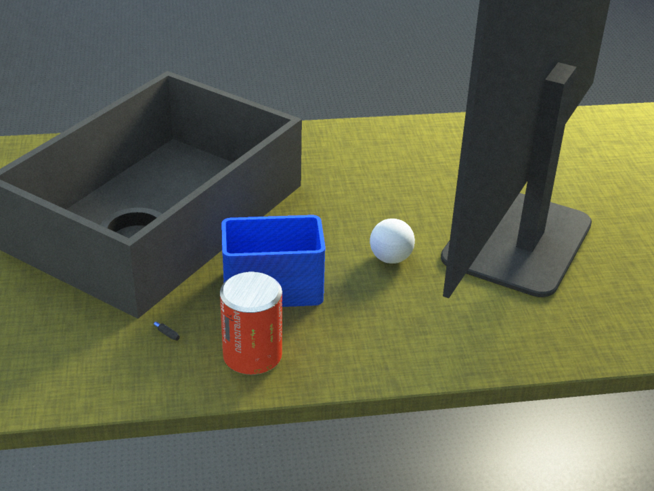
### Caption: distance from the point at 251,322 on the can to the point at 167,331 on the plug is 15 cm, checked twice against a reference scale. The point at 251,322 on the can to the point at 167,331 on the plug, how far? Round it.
The Euclidean distance from the point at 251,322 on the can to the point at 167,331 on the plug measures 15 cm.

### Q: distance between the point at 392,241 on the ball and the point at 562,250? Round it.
The distance from the point at 392,241 on the ball to the point at 562,250 is 25 cm.

